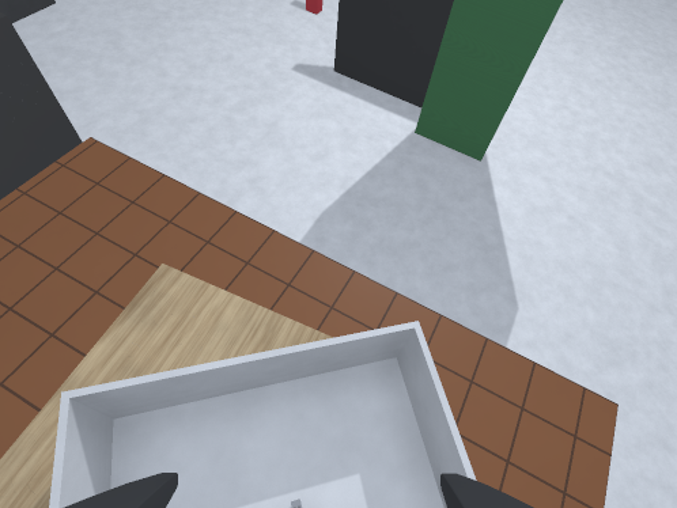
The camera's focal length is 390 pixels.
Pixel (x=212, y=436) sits 34.5 cm from the camera.
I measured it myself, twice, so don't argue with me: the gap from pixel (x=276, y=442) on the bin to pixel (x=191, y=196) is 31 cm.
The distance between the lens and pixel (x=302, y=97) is 183.4 cm.
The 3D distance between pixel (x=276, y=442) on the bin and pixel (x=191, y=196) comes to 31 cm.
